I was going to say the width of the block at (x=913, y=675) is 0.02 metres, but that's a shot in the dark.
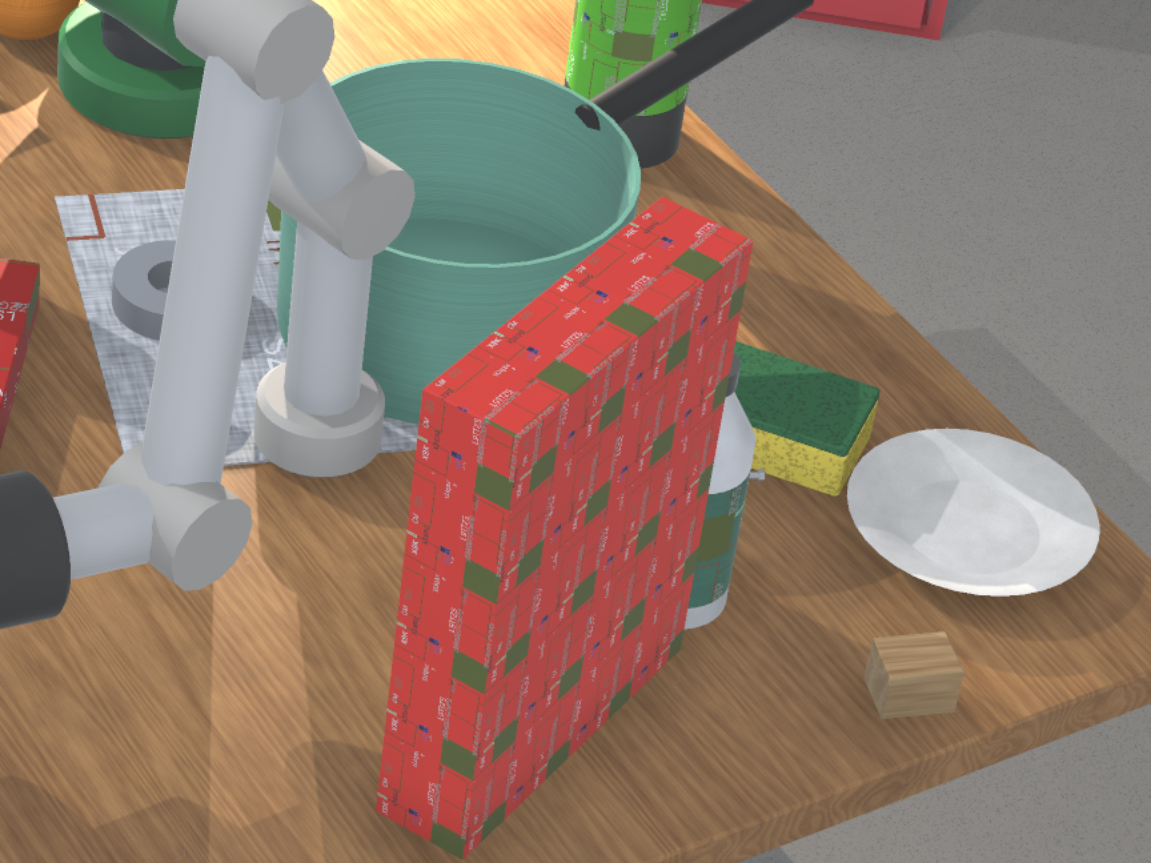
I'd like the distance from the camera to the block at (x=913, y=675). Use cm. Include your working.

Physical size: about 5.3 cm
Endpoints: (865, 679), (962, 670)
Size in pixels = sqrt((962 - 865)^2 + (679 - 670)^2) = 97 px
Focal length: about 3760 px
Depth = focal length * physical size / size in pixels = 3760 * 5.3 / 97 = 205.4 cm
